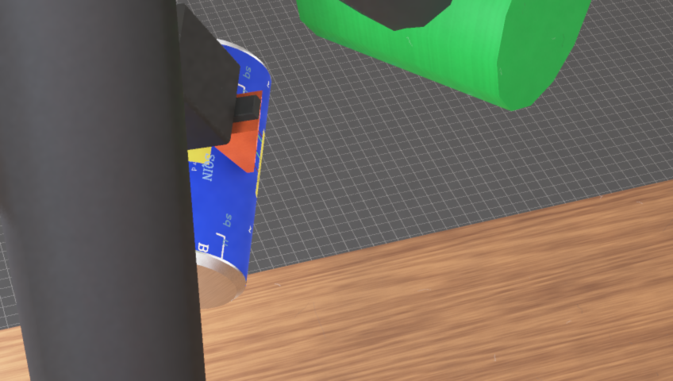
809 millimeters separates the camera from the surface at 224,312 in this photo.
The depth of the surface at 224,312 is 809 millimeters.
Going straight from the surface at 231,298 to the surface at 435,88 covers 1197 millimeters.
